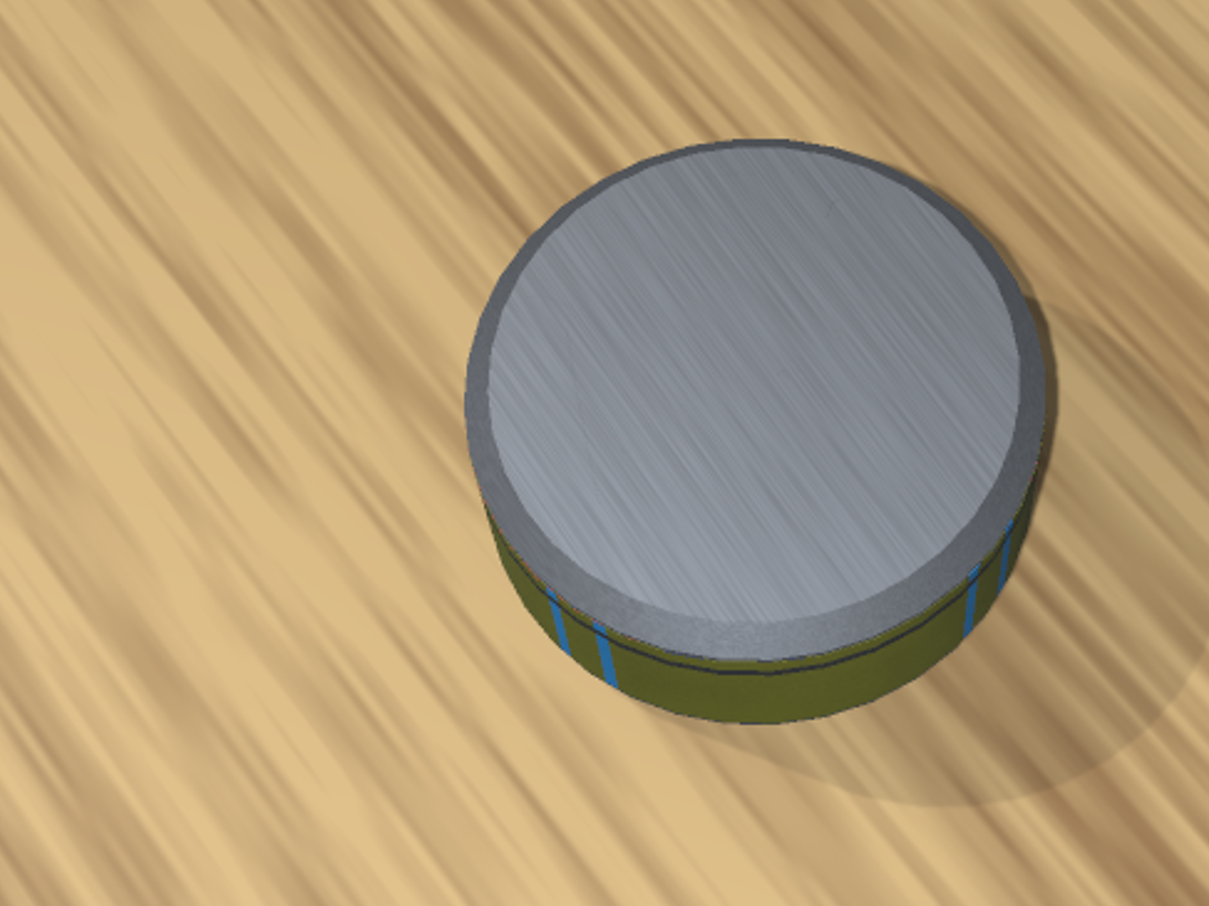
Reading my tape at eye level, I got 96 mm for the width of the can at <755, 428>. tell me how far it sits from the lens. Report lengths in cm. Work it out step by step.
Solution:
Actual size = 9.6 cm (given)
Edges: (467, 431), (1041, 431)
Size in pixels = 1041 - 467 = 574 px
Focal length: about 2730 px
Distance from the camera = focal length * actual size / size in pixels = 2730 * 9.6 / 574 = 45.7 cm
